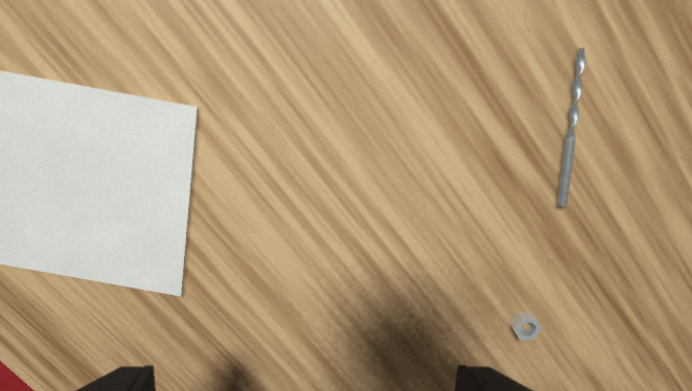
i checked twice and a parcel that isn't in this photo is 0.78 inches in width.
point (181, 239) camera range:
6.6 inches.
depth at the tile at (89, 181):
6.3 inches.
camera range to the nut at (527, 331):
7.1 inches.
